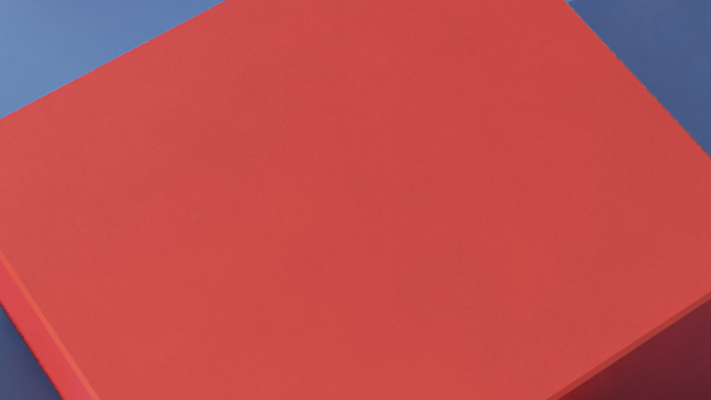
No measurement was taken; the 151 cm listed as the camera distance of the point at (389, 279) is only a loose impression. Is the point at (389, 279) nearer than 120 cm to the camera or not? Yes.
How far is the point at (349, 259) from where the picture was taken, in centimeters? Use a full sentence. The distance from the camera to the point at (349, 259) is 27 cm.
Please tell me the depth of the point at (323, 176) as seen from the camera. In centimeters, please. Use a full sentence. In camera coordinates, the point at (323, 176) has a depth of 28 cm.
